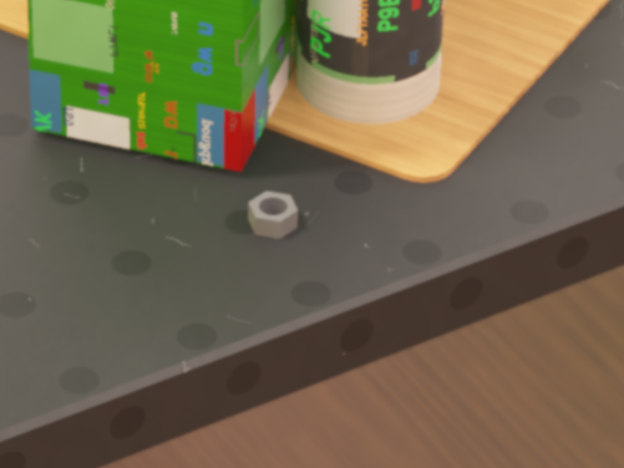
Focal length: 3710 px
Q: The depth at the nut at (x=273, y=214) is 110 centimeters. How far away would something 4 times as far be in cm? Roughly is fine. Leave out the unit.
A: 440
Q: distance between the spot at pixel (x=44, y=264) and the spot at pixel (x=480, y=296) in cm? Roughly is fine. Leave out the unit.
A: 13
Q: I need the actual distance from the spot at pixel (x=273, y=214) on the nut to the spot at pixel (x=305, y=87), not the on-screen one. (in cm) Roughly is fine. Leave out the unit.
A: 6
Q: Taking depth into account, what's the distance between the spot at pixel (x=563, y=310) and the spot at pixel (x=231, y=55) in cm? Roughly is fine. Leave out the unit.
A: 122
